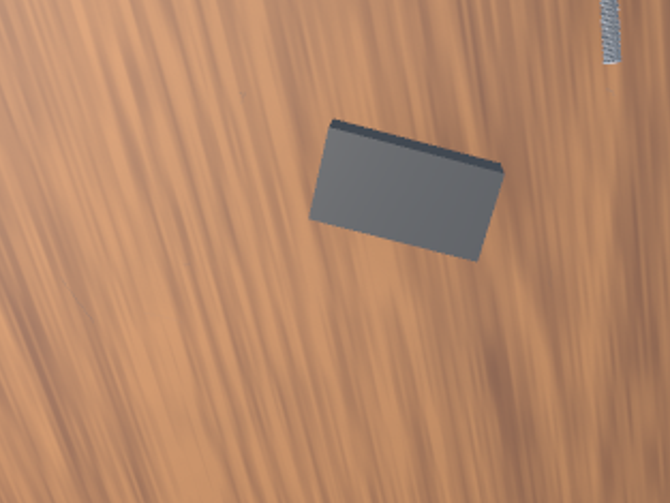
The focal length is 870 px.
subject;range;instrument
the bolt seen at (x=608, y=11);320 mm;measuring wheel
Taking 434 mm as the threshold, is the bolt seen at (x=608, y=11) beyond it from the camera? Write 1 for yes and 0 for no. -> 0
